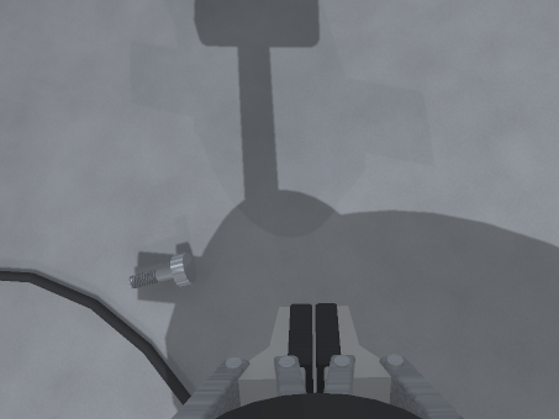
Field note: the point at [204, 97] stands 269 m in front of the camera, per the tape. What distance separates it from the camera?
Roughly 269 mm. The 269 m figure must have the wrong number or unit.
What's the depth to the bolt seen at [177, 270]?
approximately 229 mm
